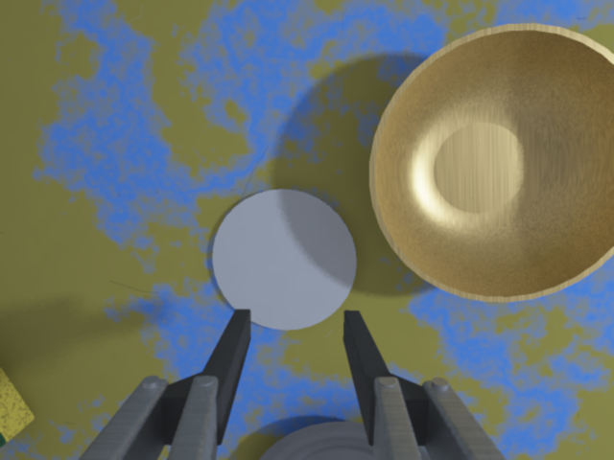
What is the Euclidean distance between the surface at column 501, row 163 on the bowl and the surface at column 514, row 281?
7.1 cm.

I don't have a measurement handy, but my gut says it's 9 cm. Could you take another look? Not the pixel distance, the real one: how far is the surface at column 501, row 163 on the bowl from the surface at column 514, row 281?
7.1 cm.

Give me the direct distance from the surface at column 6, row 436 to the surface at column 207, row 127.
26.1 cm.

